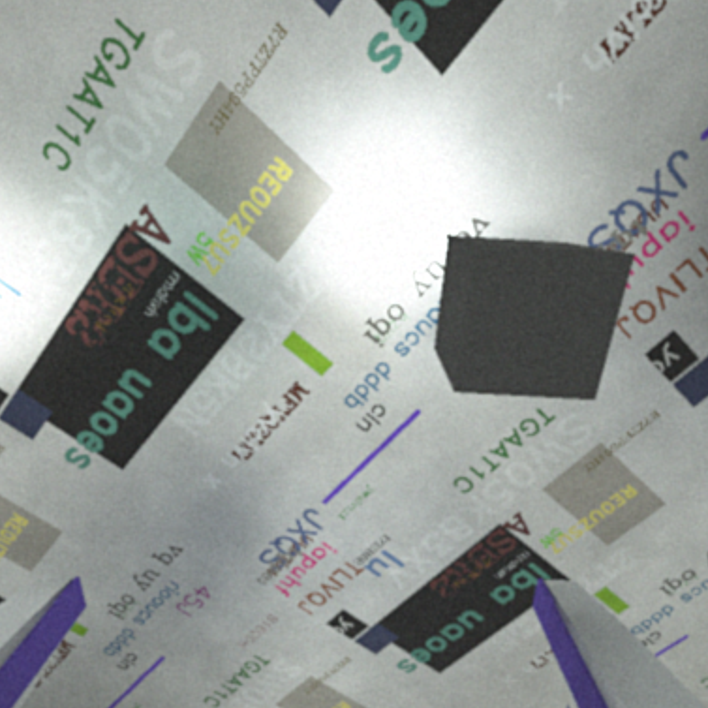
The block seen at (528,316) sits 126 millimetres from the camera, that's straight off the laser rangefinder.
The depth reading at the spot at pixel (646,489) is 197 millimetres.
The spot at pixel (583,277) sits 122 millimetres from the camera.
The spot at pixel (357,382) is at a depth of 185 millimetres.
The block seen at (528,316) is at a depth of 126 millimetres.
